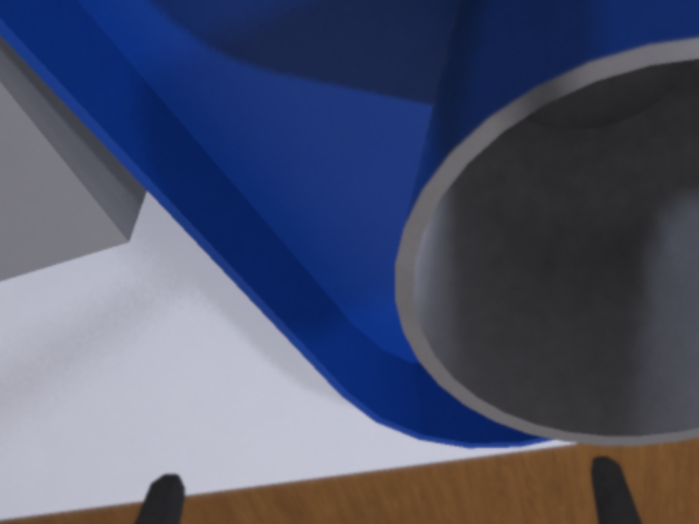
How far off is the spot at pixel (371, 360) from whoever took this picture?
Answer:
About 271 mm.
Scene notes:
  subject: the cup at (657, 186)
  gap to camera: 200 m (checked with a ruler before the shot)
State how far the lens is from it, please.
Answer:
About 196 mm, going by the photo. Is 200 m a typo?
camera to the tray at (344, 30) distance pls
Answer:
About 205 mm.
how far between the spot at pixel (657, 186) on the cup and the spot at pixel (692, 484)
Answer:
About 1918 mm.
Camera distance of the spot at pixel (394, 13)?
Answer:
About 201 mm.
